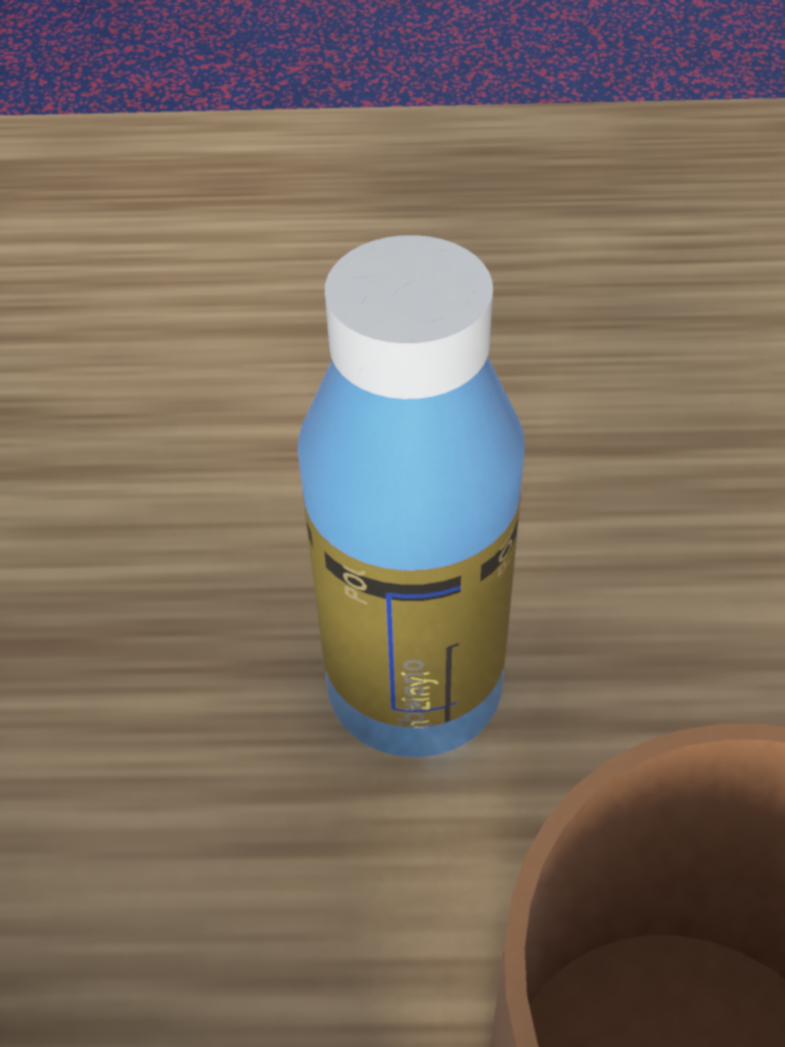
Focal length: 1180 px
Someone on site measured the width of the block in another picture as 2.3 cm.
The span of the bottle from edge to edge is 4.4 cm.
